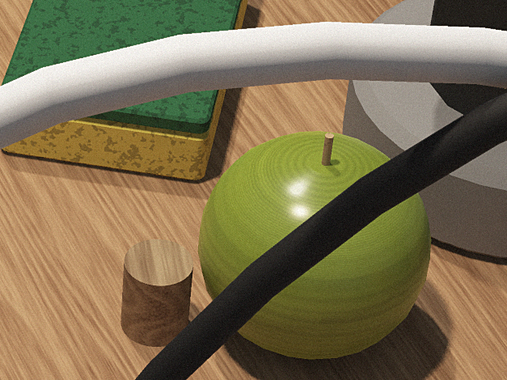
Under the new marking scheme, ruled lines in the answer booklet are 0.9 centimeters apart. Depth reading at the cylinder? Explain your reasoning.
Physical size ≈ 2.0 cm
Endpoints: (122, 291), (190, 295)
Size in pixels = √((190 − 122)² + (295 − 291)²) = 68 px
Focal length ≈ 2140 px
Distance from the camera = focal length × physical size / size in pixels = 2140 × 2.0 / 68 = 62.9 cm
